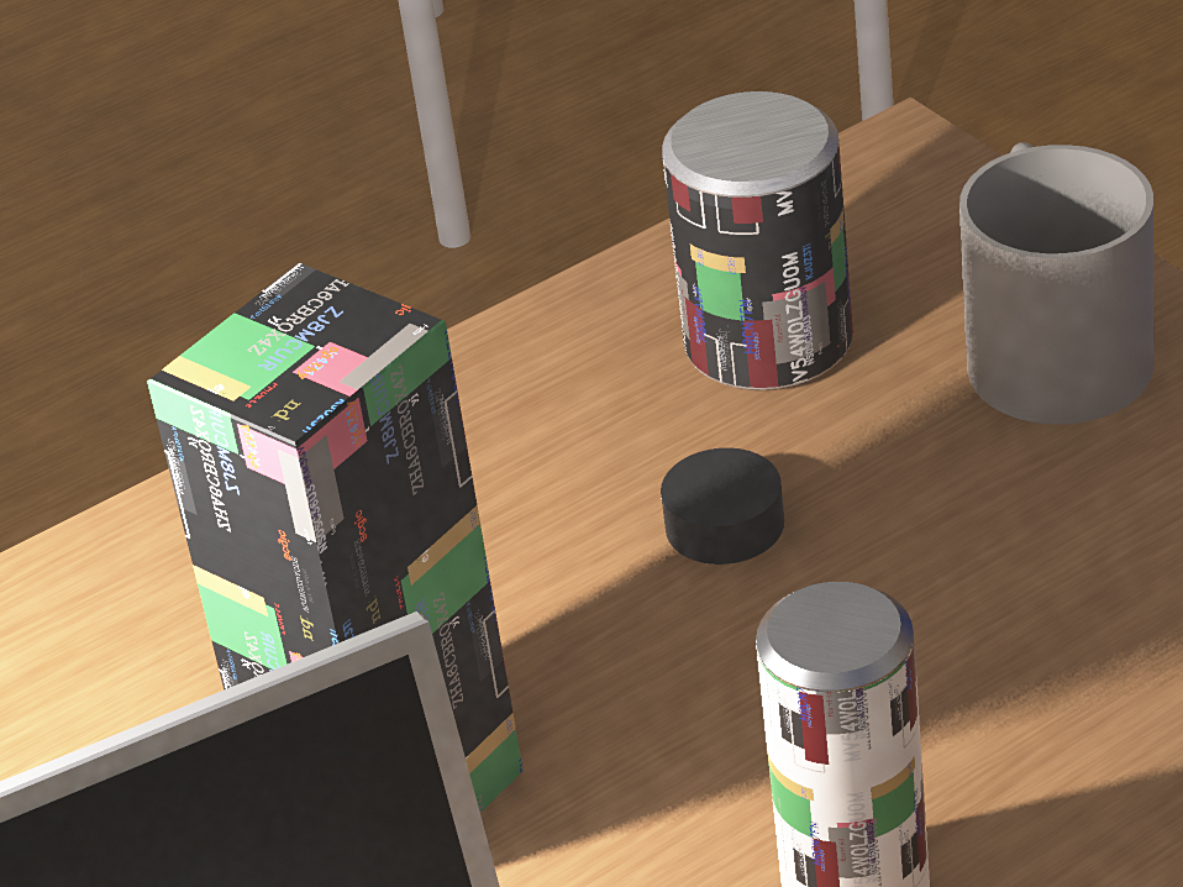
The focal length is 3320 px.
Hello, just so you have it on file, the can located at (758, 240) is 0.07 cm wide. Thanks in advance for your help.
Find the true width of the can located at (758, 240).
It looks closer to 0.07 meters, so I'd double-check that 0.07 cm.
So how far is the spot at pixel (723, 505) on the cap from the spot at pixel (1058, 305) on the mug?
Approximately 0.16 meters.
